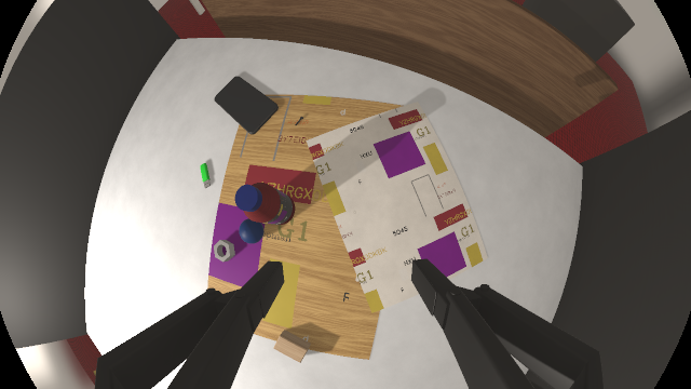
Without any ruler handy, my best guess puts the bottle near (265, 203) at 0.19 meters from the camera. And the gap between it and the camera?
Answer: I'd say 0.255 meters.
